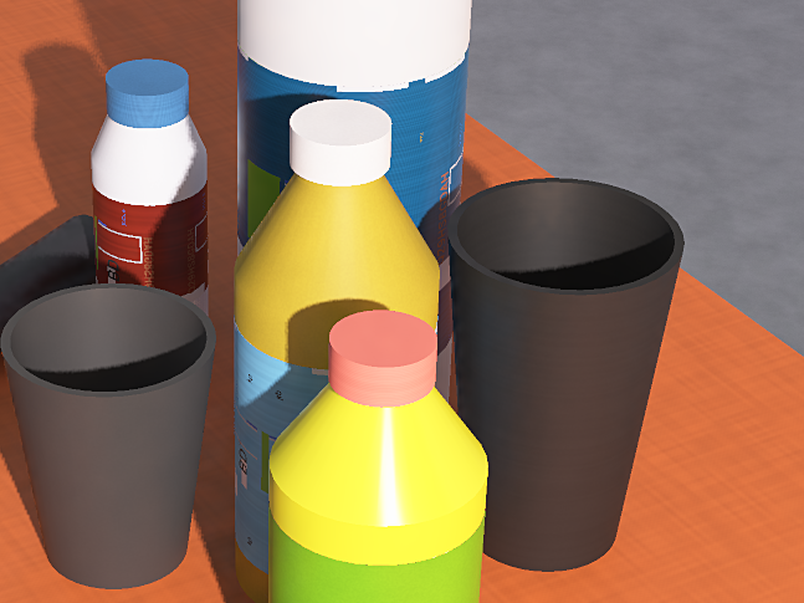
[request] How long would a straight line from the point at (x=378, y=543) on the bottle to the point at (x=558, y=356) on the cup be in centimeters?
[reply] 11.2
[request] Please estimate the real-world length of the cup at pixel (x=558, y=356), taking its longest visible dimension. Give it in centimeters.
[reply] 12.8
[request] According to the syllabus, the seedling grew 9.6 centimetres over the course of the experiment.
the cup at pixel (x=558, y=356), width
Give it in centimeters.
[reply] 6.4
